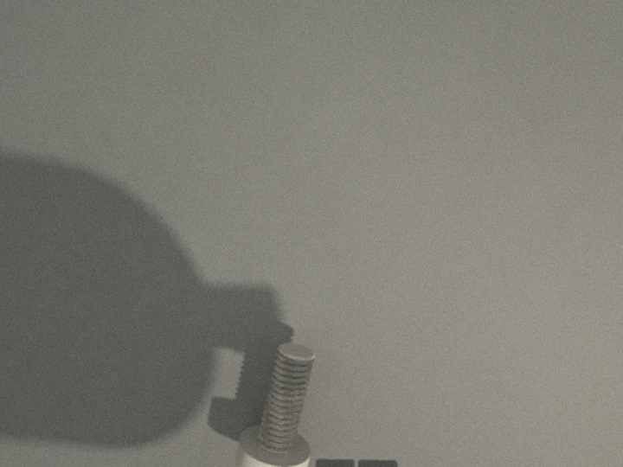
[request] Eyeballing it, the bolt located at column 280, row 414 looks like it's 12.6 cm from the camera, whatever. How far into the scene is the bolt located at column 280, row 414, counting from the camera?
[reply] ~15.3 cm
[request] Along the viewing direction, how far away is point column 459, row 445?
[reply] ~17.1 cm
